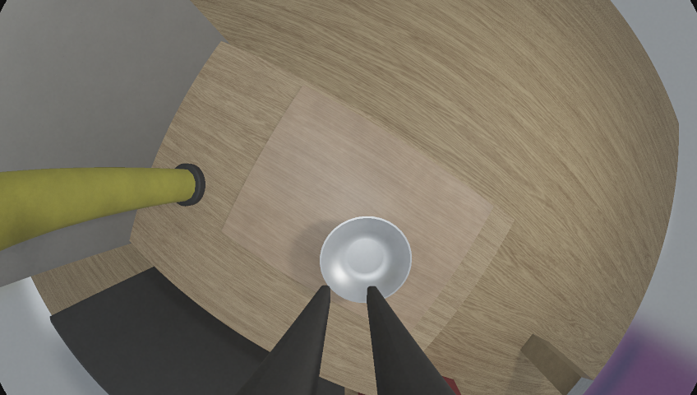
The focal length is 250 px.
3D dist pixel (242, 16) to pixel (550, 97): 235.8 centimetres
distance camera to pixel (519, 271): 141.1 centimetres
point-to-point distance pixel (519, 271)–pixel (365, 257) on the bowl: 158.6 centimetres
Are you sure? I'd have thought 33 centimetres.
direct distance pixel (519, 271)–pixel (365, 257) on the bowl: 158.6 centimetres
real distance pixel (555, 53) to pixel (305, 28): 202.5 centimetres
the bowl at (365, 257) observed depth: 45.2 centimetres
